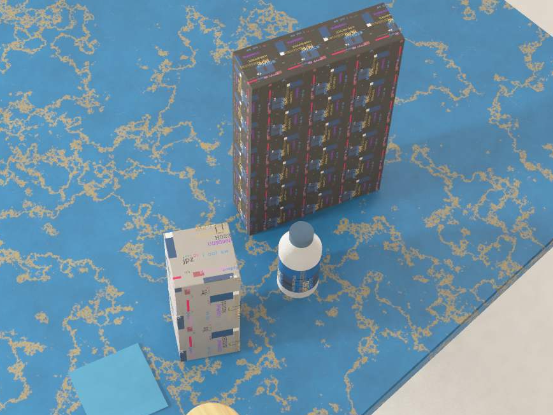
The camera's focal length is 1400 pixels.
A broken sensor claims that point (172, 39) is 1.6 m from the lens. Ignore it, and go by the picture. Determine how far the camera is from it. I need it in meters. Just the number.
1.98
